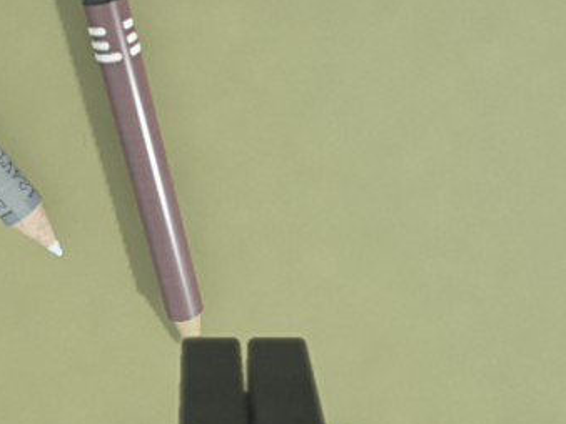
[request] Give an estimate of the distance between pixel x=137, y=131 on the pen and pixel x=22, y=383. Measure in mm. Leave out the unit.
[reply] 85
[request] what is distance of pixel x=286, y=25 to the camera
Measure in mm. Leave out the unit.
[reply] 184
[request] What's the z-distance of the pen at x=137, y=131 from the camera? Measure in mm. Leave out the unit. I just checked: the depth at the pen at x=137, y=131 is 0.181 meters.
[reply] 181
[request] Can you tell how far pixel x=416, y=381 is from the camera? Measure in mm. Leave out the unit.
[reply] 240
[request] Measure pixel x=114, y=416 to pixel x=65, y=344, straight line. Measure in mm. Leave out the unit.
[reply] 28
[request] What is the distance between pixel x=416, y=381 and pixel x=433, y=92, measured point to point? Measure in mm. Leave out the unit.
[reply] 86
